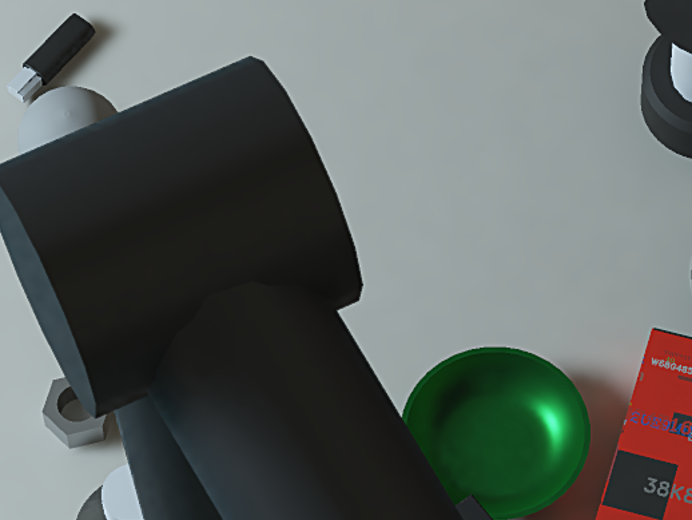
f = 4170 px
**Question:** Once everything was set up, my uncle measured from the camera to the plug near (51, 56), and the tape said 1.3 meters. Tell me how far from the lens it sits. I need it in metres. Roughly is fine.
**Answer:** 1.3

